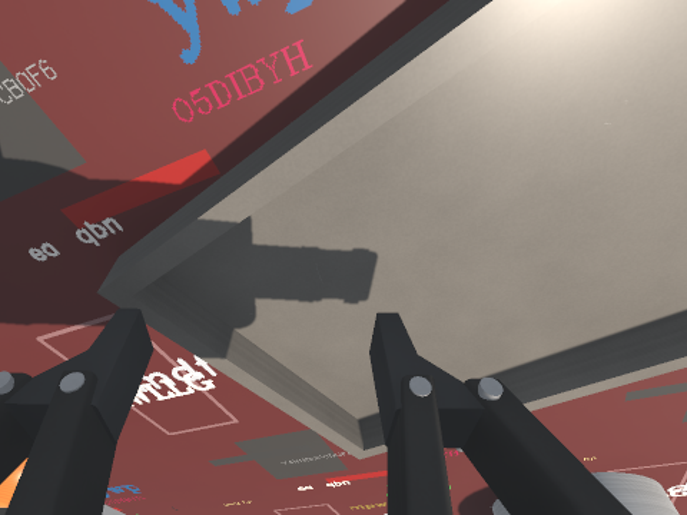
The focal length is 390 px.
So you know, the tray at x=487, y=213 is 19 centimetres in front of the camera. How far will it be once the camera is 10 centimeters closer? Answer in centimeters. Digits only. 9
